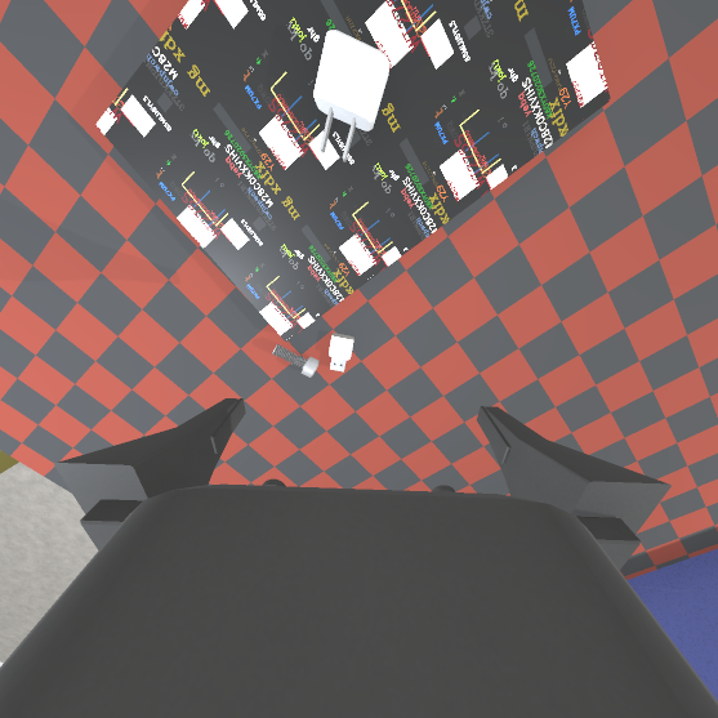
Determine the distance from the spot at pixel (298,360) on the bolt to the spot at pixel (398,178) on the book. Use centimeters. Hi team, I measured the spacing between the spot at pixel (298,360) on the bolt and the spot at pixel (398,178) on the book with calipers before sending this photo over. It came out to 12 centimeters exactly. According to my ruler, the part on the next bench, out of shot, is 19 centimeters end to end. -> 12
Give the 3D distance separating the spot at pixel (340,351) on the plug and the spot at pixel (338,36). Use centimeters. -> 14.2
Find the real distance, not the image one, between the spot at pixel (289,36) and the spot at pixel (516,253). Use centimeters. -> 15.3
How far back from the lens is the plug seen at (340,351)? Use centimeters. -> 17.8
